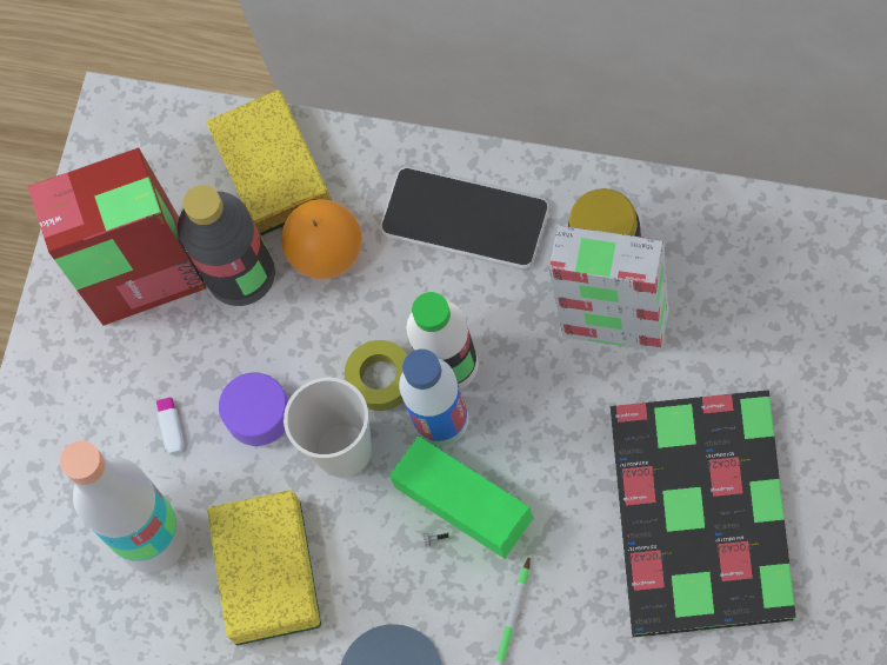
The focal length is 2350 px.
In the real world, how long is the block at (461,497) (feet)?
0.4 ft

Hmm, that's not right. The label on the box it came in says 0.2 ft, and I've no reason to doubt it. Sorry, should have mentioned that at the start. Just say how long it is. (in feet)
0.2 ft

